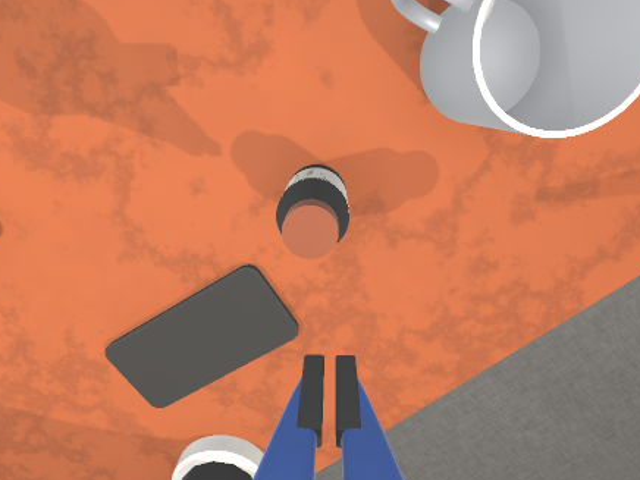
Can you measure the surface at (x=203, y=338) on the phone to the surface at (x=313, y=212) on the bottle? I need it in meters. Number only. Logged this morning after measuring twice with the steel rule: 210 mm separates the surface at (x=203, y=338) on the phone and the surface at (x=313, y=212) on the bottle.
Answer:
0.21
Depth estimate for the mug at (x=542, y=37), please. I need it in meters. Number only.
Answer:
0.278
